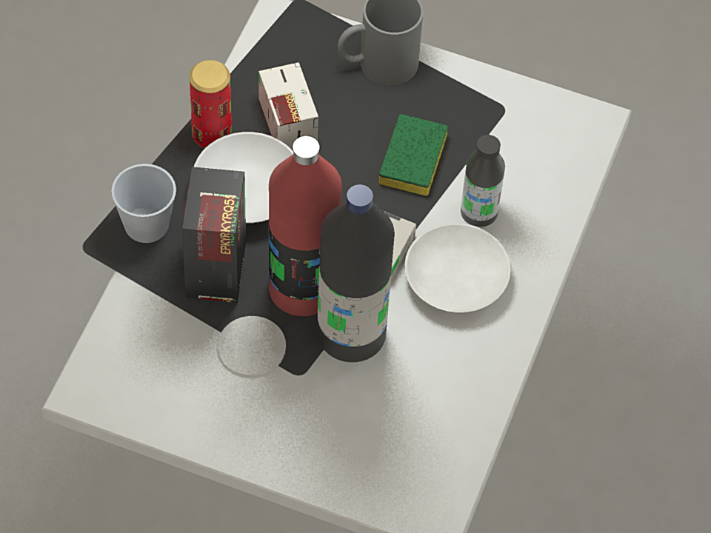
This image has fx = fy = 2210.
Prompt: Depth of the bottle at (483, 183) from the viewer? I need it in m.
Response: 2.82m

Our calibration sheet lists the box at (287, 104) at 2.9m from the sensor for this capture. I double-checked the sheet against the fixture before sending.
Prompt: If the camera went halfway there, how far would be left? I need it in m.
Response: 1.45m

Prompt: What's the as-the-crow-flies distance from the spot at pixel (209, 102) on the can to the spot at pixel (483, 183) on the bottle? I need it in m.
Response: 0.37m

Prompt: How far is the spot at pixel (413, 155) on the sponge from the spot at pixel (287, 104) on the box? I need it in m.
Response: 0.18m

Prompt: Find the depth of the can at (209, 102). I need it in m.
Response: 2.84m

